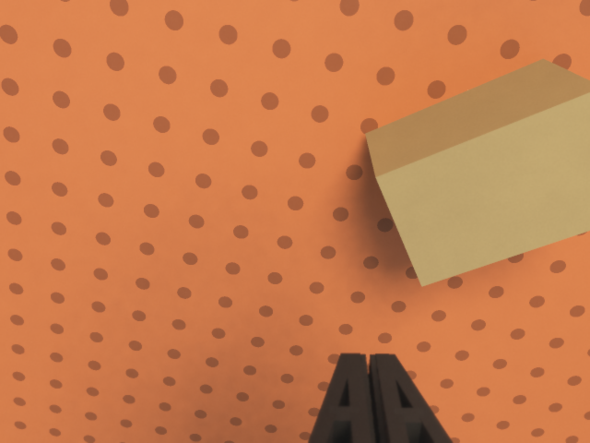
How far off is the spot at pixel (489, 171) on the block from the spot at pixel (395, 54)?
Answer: approx. 5.4 centimetres
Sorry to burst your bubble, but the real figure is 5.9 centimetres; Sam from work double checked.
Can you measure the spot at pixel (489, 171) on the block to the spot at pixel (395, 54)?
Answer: 5.9 centimetres
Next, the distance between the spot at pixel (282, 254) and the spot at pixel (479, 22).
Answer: approx. 12.3 centimetres
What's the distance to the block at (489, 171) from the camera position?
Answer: approx. 15.8 centimetres
